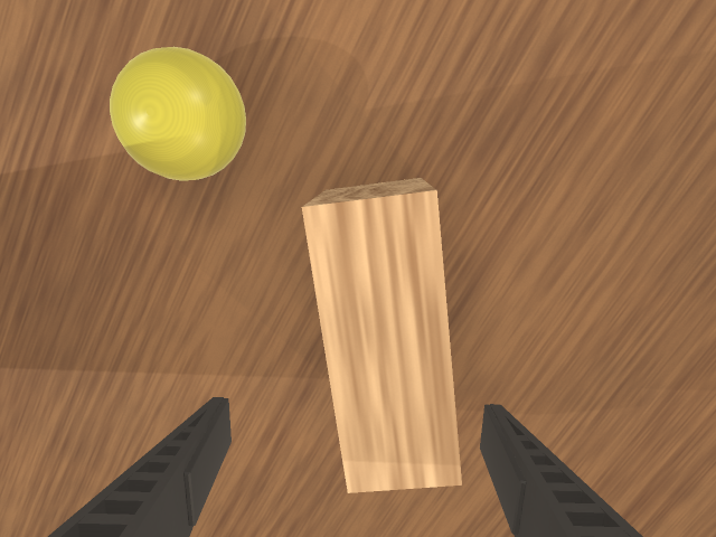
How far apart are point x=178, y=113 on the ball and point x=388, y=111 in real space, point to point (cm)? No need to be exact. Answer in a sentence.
The vector from point x=178, y=113 on the ball to point x=388, y=111 has a length of 10 cm.
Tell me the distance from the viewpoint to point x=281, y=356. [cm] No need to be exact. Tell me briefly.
The depth of point x=281, y=356 is 26 cm.
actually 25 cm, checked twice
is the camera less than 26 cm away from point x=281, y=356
yes
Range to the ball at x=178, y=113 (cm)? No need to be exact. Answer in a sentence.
The ball at x=178, y=113 has a depth from the camera of 17 cm.
